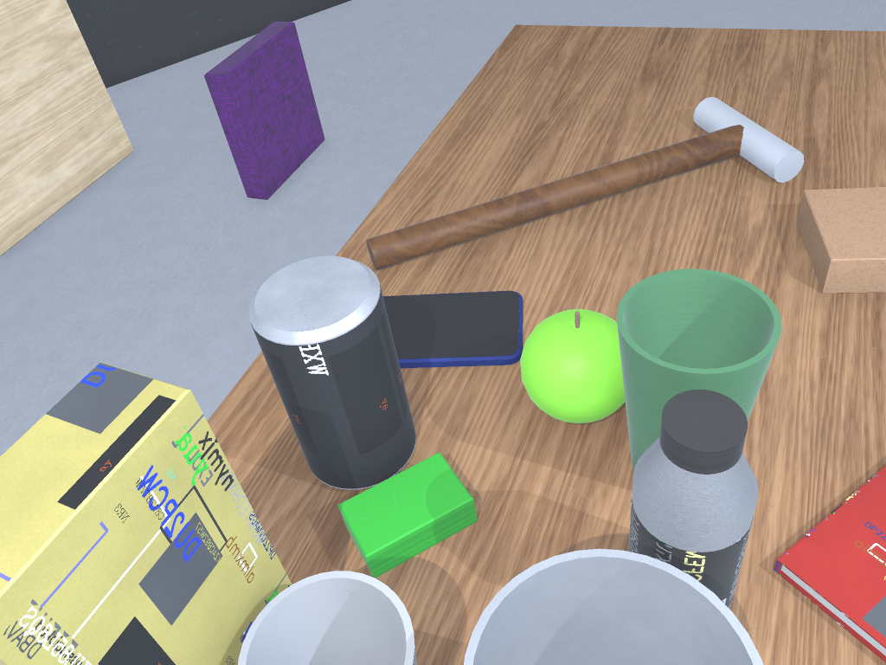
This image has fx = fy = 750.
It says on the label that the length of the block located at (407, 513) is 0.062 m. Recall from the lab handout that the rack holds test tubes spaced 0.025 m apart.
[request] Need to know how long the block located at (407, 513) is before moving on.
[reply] Based on your figure, 0.062 m.
